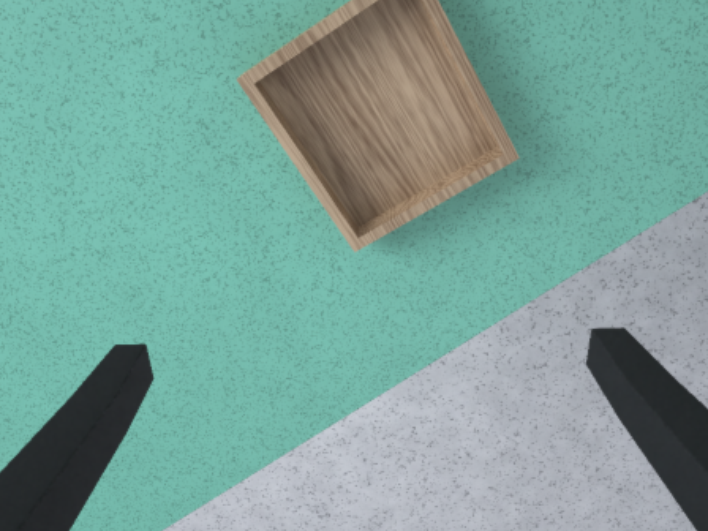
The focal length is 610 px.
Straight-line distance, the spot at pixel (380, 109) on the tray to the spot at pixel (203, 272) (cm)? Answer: 17.4
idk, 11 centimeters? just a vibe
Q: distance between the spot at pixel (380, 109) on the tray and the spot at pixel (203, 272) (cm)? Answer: 17.4
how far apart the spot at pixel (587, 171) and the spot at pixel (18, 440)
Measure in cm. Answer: 50.1
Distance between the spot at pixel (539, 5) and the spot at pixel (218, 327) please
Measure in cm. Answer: 31.5
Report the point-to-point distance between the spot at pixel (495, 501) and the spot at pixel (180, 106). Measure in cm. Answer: 153.6
